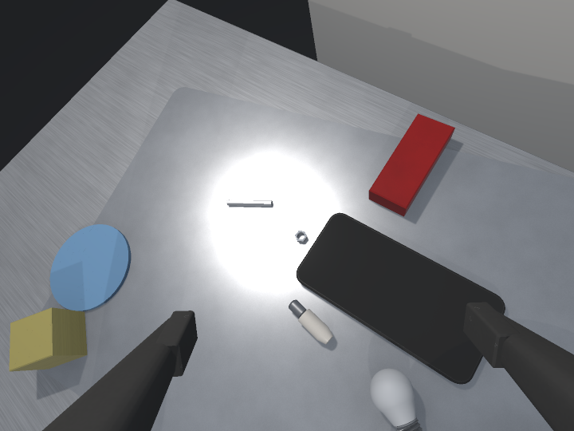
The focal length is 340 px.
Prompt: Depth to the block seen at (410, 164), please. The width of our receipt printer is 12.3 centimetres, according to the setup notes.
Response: Roughly 29.2 centimetres.

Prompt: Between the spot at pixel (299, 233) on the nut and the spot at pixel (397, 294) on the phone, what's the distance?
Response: Roughly 9.6 centimetres.

